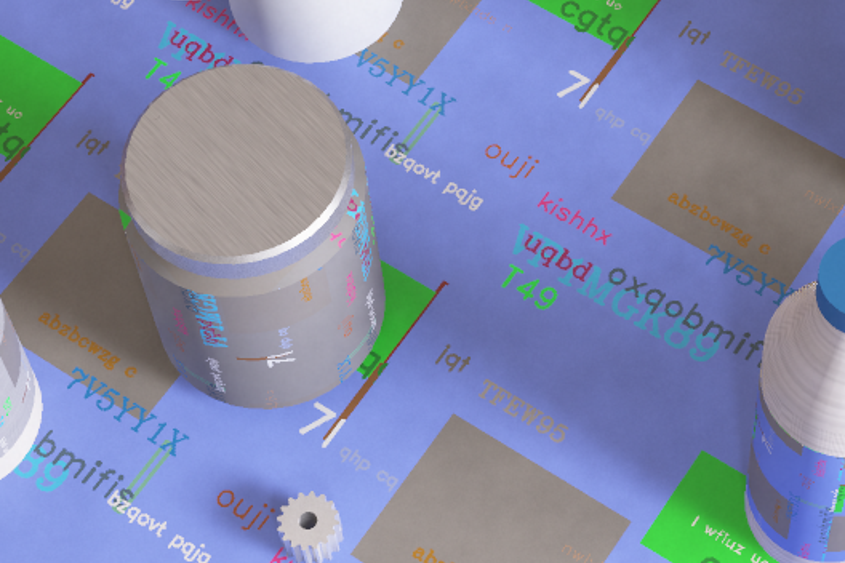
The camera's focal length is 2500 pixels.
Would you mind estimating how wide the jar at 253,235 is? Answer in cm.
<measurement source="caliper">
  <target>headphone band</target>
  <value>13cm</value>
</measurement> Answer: approximately 8cm
